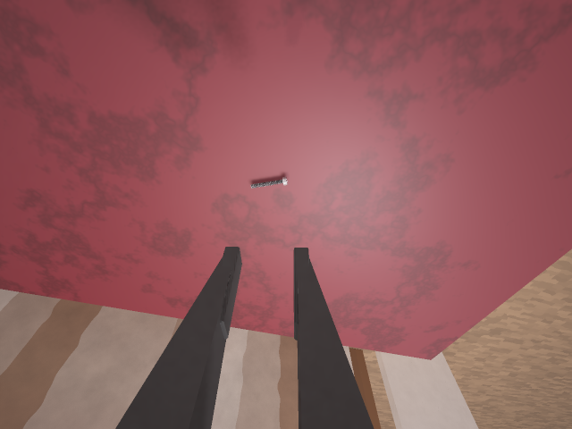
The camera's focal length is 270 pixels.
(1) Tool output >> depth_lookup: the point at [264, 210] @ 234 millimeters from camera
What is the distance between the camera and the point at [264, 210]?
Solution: 234 millimeters.
